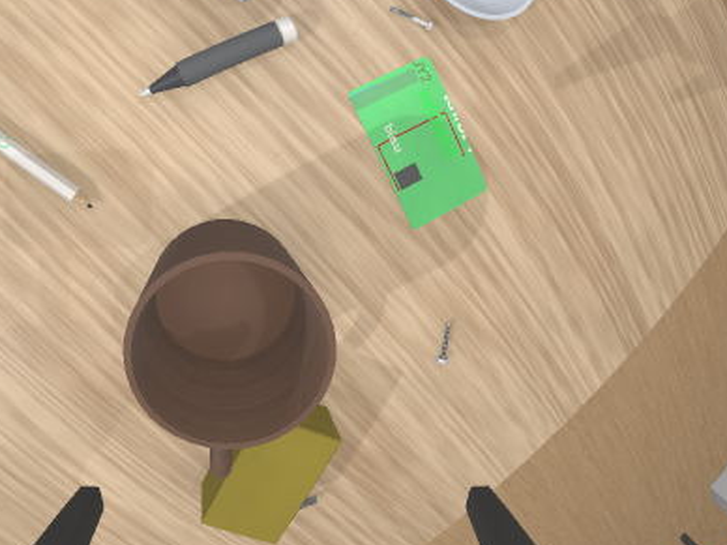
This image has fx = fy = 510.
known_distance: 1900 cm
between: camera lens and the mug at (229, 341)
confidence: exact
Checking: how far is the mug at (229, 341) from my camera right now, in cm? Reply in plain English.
I think there's been a mix-up: it looks like 27.5 cm, not 1900 cm.
